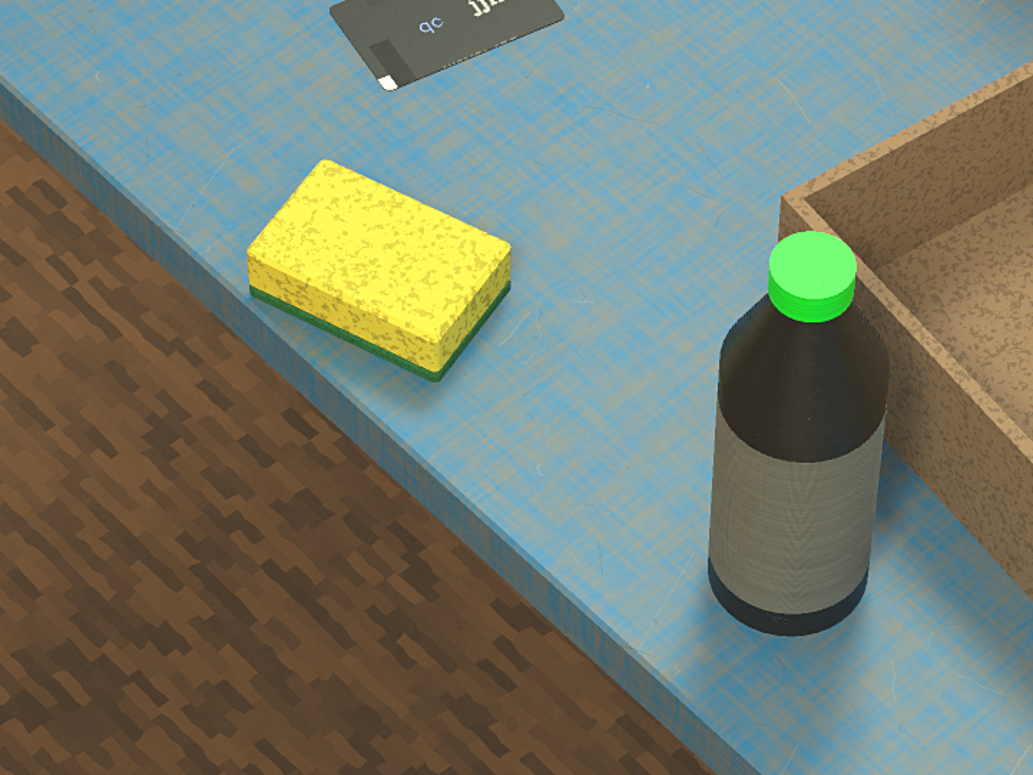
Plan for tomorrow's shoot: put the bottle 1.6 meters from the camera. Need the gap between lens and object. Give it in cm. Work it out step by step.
Actual size ≈ 6.0 cm
Edge pixels: (714, 428), (882, 439)
Size in the image = sqrt((882 - 714)^2 + (439 - 428)^2) = 168 px
Focal length ≈ 4200 px
Depth = focal length * actual size / size in the image = 4200 * 6.0 / 168 = 150.0 cm
